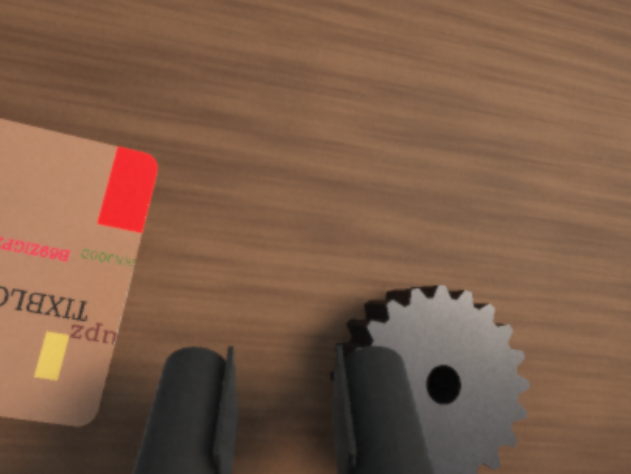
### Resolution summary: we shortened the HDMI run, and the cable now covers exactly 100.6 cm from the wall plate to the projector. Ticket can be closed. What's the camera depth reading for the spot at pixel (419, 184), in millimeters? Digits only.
121

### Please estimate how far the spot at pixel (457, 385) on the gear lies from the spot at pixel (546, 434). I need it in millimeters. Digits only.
34

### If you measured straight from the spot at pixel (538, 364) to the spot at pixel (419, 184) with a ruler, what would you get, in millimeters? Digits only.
50

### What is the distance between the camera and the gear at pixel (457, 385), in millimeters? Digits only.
104

